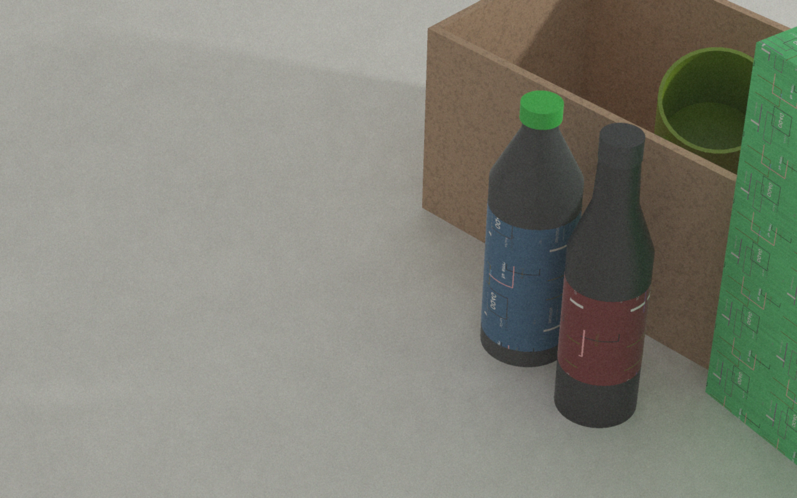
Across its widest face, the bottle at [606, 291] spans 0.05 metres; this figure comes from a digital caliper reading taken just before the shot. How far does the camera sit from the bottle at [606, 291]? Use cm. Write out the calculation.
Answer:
Physical span: about 5.0 cm (given)
Edge pixels: (564, 270), (651, 280)
Span in pixels = sqrt((651 - 564)^2 + (280 - 270)^2) = 88 px
Focal length: about 2000 px
Distance = focal length * physical span / span in pixels = 2000 * 5.0 / 88 = 113.6 cm
